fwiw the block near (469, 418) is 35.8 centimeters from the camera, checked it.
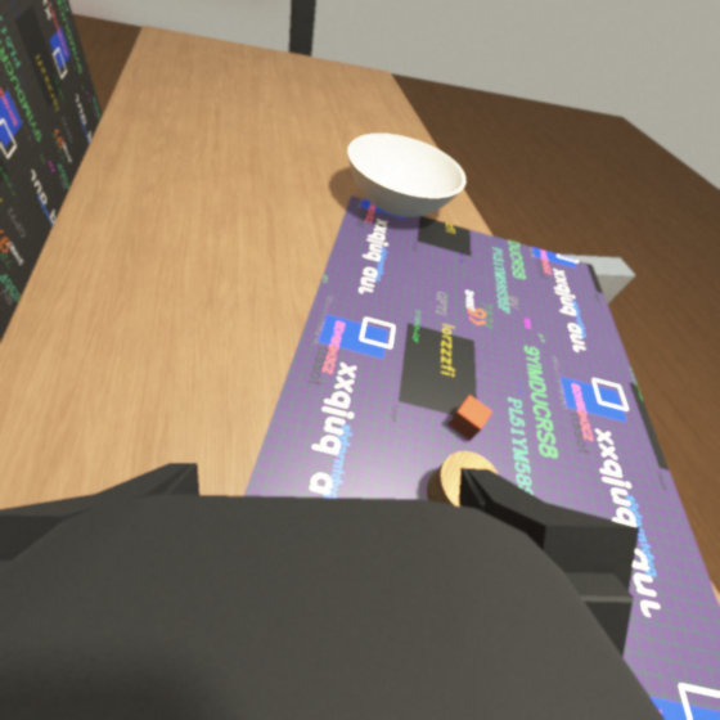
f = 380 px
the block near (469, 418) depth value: 35.8 centimeters
